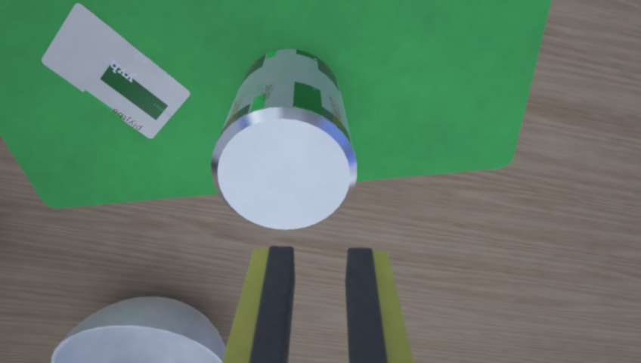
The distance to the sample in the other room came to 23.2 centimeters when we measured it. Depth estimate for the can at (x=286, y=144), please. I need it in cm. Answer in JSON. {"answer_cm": 17.4}
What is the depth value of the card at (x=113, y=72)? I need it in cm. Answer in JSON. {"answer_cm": 26}
